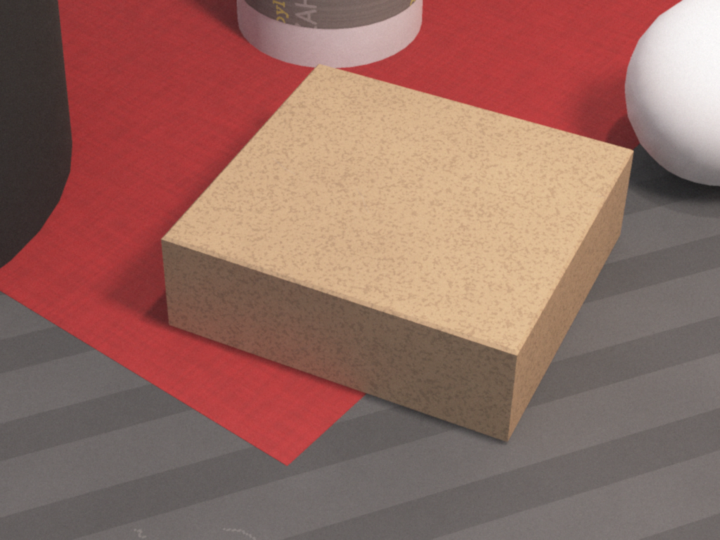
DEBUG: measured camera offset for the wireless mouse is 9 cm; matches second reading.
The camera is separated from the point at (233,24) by 53 cm.
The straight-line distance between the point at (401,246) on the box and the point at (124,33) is 18 cm.
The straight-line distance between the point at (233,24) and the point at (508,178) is 15 cm.
